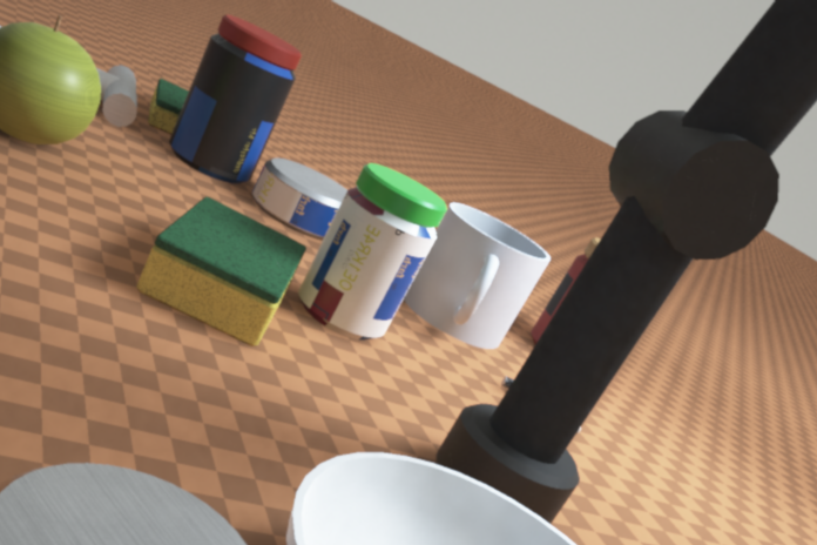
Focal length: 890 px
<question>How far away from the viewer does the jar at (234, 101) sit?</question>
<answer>Approximately 70.1 centimeters</answer>
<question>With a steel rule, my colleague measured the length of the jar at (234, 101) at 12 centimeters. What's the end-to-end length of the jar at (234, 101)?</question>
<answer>12 centimeters</answer>
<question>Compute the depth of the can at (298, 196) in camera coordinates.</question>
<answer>Approximately 69.2 centimeters</answer>
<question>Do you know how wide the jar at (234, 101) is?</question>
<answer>Approximately 7.1 centimeters</answer>
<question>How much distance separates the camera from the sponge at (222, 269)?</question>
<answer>Approximately 46.3 centimeters</answer>
